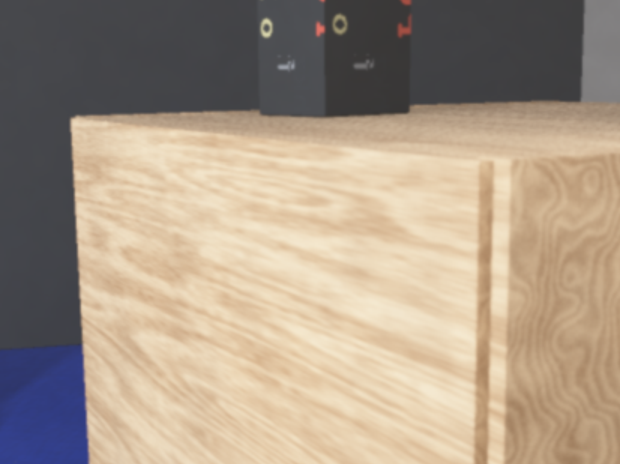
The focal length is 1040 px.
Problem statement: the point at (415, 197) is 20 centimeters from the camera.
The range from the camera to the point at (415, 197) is 20 centimeters.
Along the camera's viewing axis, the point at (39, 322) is 81.3 centimeters out.
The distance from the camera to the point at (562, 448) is 19.3 centimeters.
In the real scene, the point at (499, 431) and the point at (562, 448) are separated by 1.5 centimeters, point to point.
